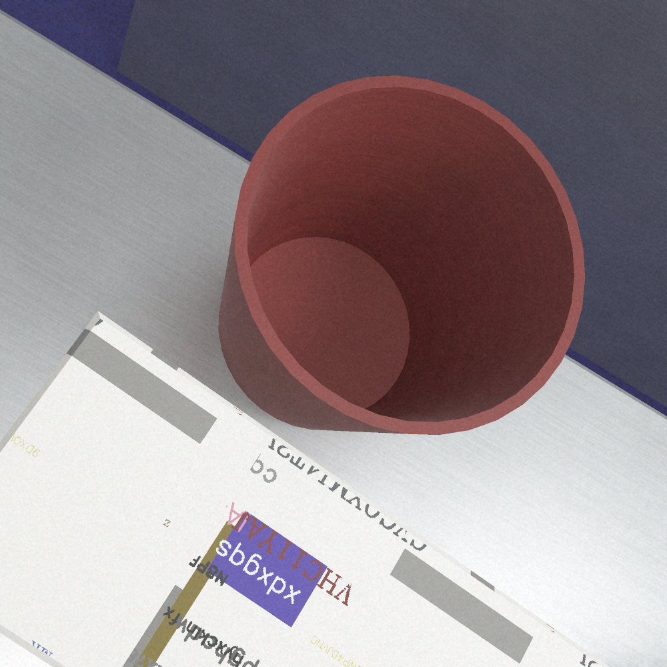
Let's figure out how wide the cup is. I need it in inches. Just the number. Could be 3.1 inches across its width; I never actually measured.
3.5
